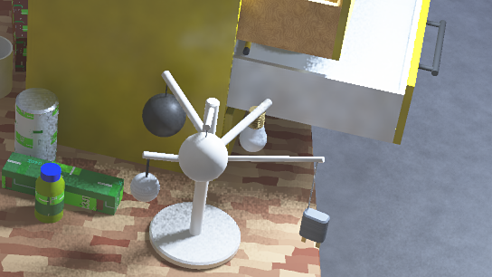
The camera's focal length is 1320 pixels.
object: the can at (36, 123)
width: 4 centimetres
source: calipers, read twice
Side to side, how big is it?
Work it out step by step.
True size = 4.0 cm (as stated)
There's nothing to calculate: the width is 4.0 cm.
